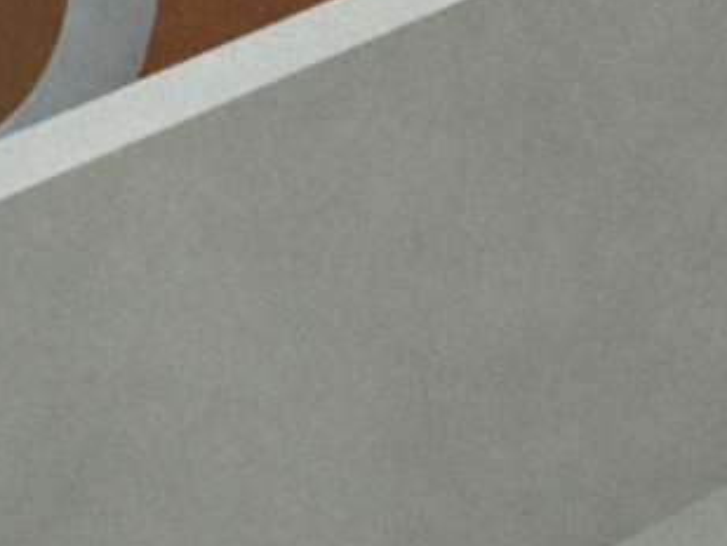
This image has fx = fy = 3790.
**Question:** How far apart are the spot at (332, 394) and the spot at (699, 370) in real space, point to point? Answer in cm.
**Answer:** 5.2 cm

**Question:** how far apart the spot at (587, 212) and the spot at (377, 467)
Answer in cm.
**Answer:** 3.3 cm

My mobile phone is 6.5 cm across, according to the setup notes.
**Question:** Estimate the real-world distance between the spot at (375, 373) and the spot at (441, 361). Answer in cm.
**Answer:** 0.9 cm

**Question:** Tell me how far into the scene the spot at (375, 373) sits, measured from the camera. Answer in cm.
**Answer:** 37.2 cm

